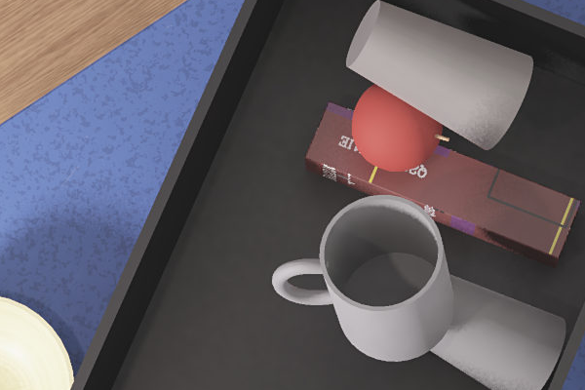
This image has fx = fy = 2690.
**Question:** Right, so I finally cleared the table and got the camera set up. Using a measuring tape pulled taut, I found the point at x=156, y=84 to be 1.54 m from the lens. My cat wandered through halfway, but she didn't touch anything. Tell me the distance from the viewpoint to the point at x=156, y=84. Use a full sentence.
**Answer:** Relative to the camera, the point at x=156, y=84 sits at a depth of 1.54 m.

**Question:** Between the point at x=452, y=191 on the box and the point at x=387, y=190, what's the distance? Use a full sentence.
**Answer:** The segment joining the point at x=452, y=191 on the box and the point at x=387, y=190 has a length of 0.04 m.

